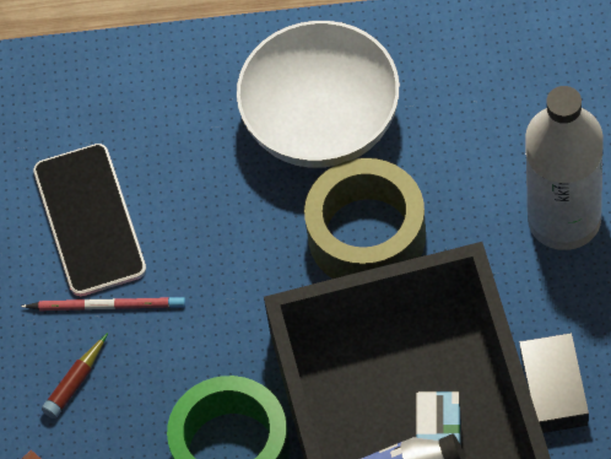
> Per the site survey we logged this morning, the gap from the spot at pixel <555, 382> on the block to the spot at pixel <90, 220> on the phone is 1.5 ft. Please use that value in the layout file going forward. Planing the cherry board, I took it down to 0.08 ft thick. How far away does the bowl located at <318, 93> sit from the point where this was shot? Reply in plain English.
In camera coordinates, the bowl located at <318, 93> has a depth of 9.8 ft.
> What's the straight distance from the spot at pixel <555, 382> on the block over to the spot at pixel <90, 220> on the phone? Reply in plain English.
In the real scene, the spot at pixel <555, 382> on the block and the spot at pixel <90, 220> on the phone are separated by 1.5 ft, point to point.
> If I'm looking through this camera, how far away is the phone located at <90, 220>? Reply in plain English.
In camera coordinates, the phone located at <90, 220> has a depth of 9.6 ft.
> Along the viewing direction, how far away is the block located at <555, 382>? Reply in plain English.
Measured from the camera, the block located at <555, 382> is 9.2 ft away.
